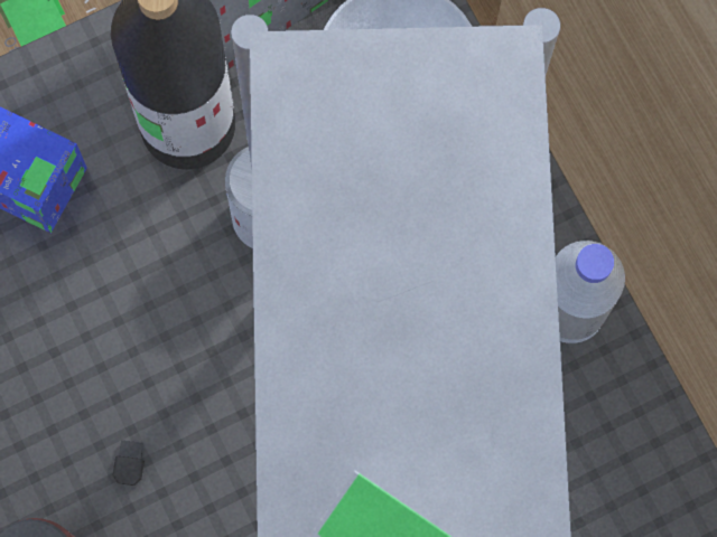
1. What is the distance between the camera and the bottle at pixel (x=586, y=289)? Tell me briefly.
Roughly 155.7 centimeters.
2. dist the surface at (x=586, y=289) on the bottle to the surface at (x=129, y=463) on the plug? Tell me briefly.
Roughly 42.7 centimeters in a straight line.
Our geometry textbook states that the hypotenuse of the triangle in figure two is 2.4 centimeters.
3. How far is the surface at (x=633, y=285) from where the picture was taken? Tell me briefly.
Depth: 237.5 centimeters.
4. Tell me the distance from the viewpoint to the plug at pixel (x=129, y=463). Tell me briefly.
165.2 centimeters or so.
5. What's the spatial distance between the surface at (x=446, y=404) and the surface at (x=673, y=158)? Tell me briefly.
Just about 101.3 centimeters.
